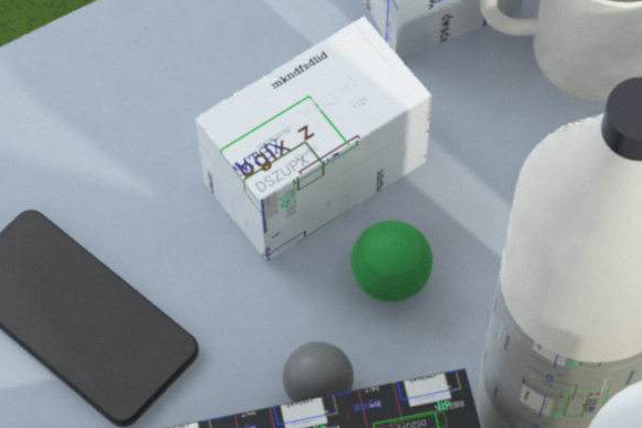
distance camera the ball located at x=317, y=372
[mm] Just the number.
950
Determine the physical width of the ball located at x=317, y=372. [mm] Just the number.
38
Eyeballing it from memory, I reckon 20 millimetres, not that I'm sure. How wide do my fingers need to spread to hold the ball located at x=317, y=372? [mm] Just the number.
38
